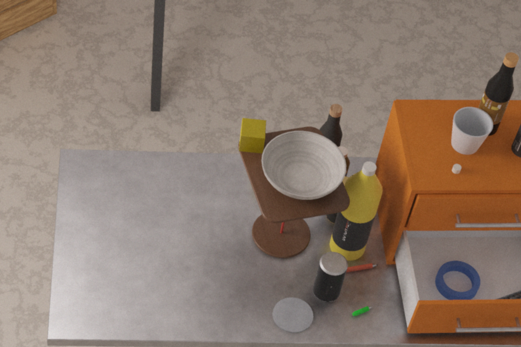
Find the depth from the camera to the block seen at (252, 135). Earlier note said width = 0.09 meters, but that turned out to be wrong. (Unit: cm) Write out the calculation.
Physical size ~ 5.6 cm
Opposite edges: (240, 134), (265, 136)
Size in pixels = sqrt((265 - 240)**2 + (136 - 134)**2) = 25 px
Focal length ~ 1160 px
Distance from the camera = focal length * physical size / size in pixels = 1160 * 5.6 / 25 = 259.8 cm
